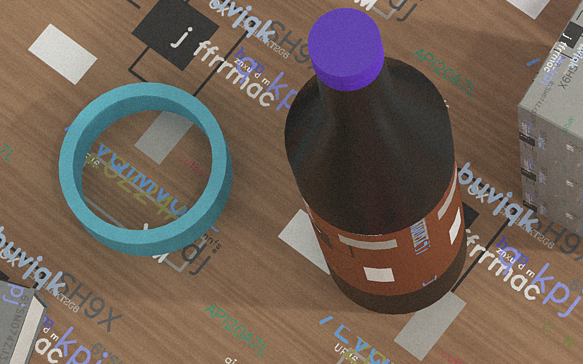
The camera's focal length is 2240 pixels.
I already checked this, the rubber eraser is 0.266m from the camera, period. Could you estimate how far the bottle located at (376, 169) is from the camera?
0.987m
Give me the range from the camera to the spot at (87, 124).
1.212m
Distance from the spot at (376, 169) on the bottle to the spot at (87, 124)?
0.27m
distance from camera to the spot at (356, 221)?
1.023m
